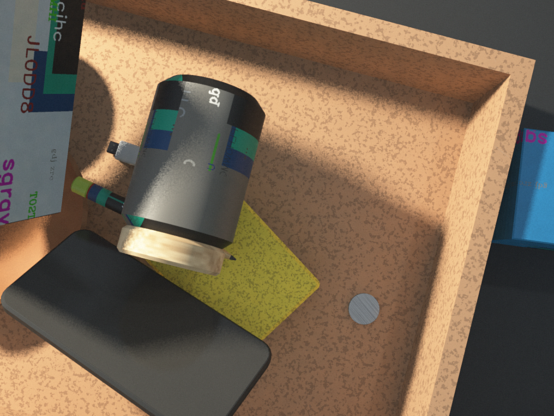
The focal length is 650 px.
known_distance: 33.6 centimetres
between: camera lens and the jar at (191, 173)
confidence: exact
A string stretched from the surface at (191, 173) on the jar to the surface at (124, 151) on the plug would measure 11.6 centimetres.
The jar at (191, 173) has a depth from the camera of 33.6 centimetres.
